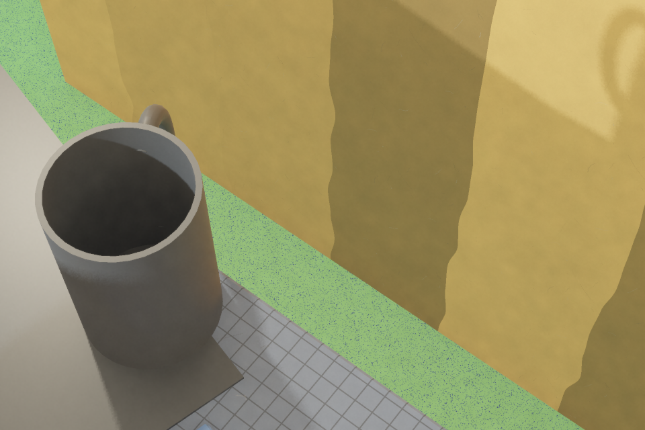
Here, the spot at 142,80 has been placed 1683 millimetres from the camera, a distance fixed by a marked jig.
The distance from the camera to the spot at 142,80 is 1683 millimetres.
